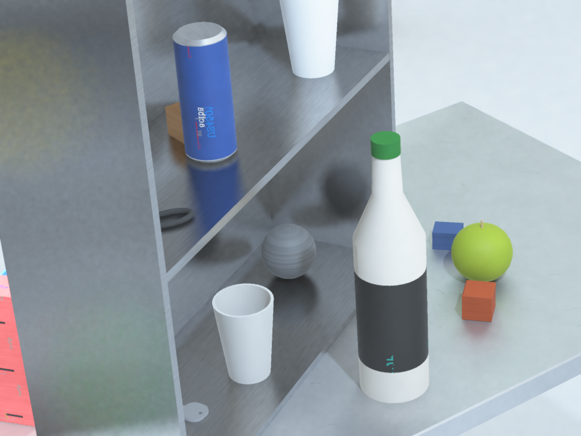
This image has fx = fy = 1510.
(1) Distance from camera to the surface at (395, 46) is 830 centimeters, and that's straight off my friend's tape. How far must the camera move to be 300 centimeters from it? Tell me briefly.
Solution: That would be 530 centimeters.
